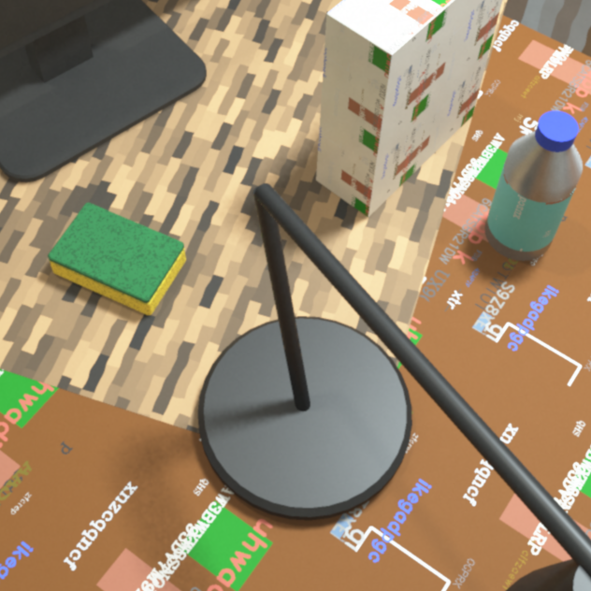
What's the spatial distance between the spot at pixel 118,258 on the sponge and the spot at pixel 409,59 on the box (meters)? 0.287
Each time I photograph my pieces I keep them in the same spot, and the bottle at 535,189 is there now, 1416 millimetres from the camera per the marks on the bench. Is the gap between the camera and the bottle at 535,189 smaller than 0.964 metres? Nope.
